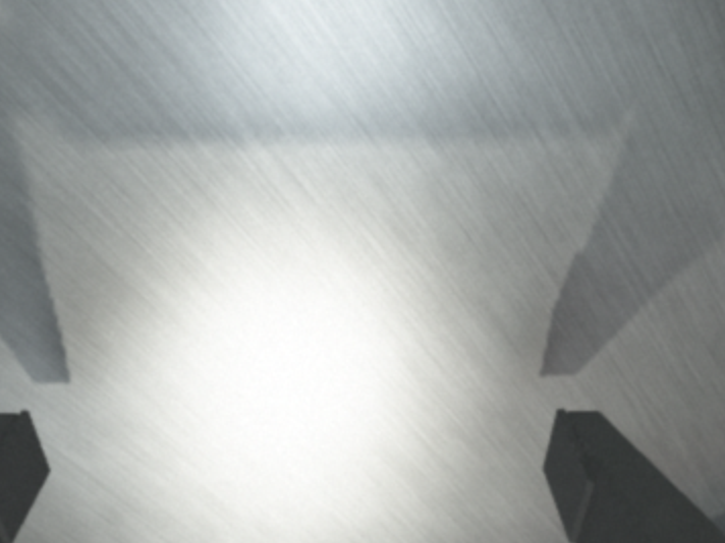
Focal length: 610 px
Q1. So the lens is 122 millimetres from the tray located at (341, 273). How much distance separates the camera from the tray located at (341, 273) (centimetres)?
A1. 12.2 cm

